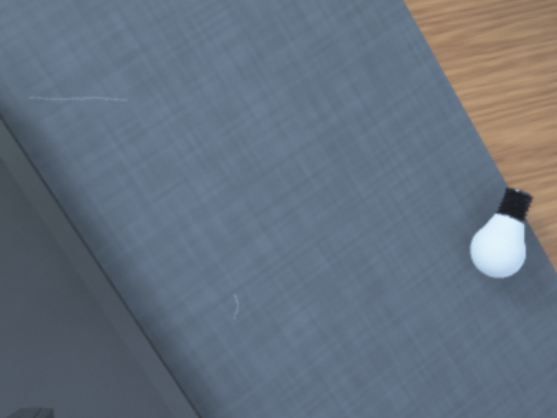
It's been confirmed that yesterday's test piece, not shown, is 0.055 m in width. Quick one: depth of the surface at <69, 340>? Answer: 0.25 m
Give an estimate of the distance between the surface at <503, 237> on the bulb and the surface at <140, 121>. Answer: 0.145 m
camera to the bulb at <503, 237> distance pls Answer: 0.276 m
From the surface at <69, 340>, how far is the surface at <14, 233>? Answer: 0.042 m
